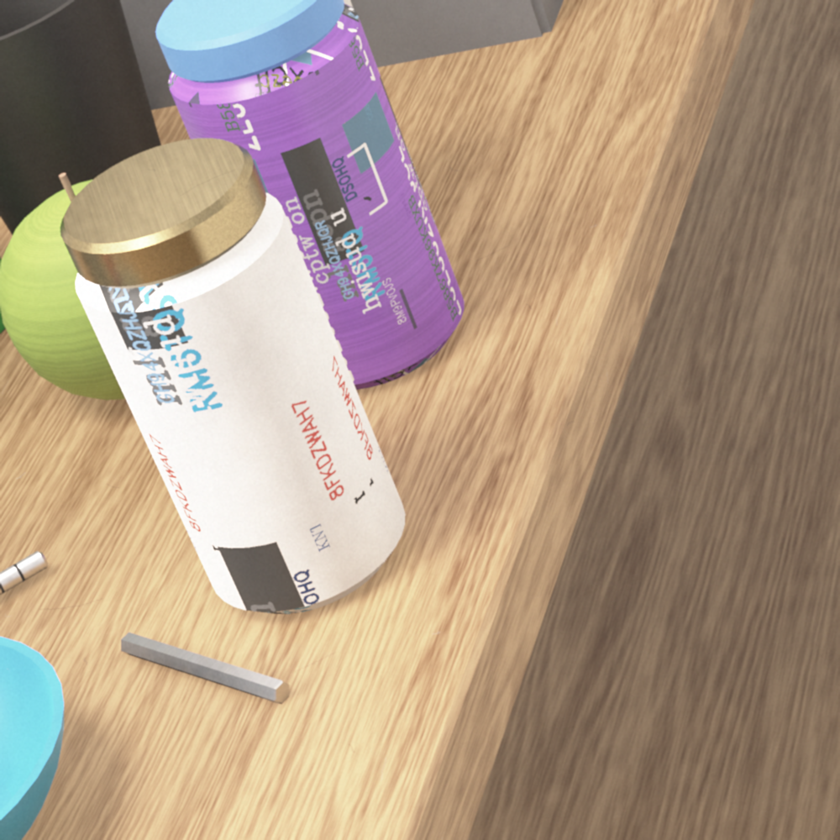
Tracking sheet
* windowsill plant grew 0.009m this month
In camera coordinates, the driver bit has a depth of 0.787m.
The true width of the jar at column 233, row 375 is 0.062m.
